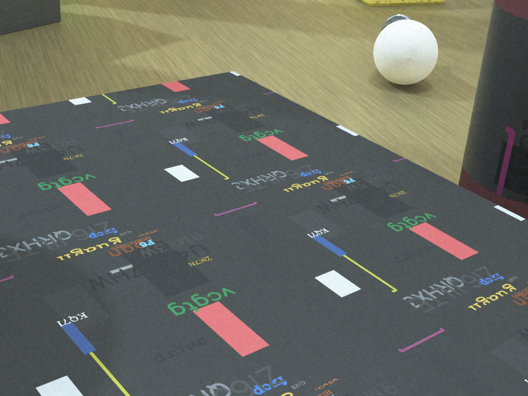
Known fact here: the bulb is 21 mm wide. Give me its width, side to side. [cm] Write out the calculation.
Actual size = 2.1 cm (your figure)
So the width is 2.1 cm.
